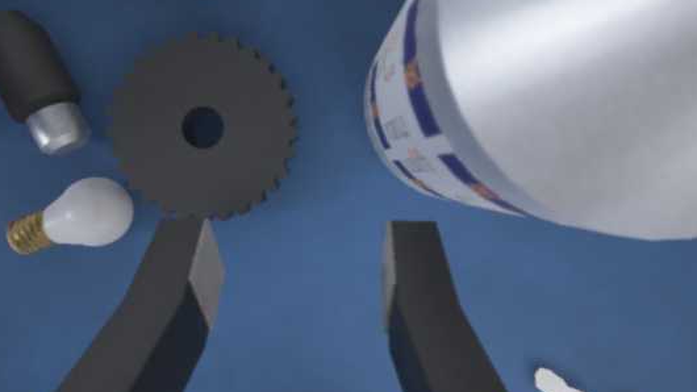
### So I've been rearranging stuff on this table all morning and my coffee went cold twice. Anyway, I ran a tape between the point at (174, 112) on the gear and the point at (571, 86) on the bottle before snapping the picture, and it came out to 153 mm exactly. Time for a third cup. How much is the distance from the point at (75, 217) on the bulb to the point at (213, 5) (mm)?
105 mm.

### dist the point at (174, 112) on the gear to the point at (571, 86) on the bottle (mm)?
153 mm.

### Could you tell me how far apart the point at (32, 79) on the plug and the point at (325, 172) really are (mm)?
121 mm.

